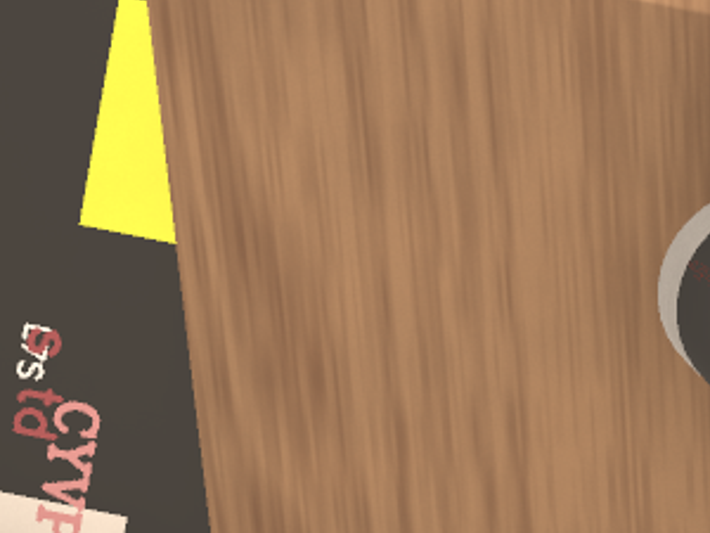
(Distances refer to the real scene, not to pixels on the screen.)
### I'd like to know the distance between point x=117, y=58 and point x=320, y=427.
10.6 cm

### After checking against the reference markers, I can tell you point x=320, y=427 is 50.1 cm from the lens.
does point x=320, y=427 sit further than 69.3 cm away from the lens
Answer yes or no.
no

